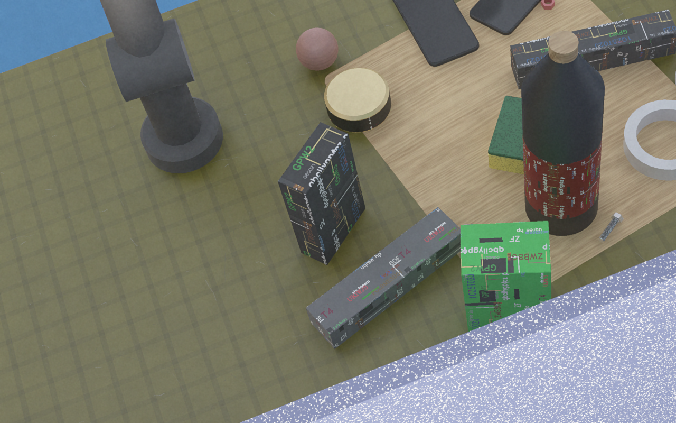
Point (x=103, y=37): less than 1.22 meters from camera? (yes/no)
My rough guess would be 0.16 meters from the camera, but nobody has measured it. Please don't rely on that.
no

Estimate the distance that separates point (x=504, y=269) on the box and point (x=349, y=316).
about 0.22 meters

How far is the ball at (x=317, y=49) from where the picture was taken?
about 1.67 meters

